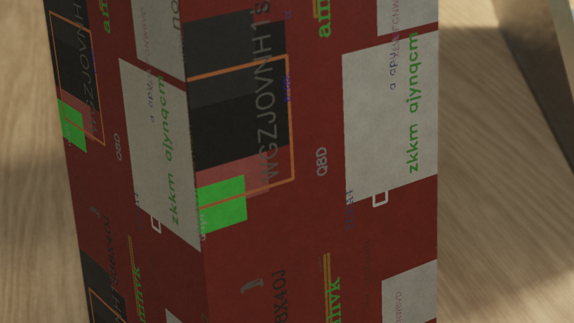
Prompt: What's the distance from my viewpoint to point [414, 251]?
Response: Approximately 26.6 centimeters.

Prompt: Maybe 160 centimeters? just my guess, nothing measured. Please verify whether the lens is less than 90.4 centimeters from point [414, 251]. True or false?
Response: True.

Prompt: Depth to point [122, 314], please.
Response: Approximately 28.4 centimeters.

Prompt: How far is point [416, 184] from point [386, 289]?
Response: Approximately 2.8 centimeters.

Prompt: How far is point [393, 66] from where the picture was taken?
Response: Approximately 24.4 centimeters.

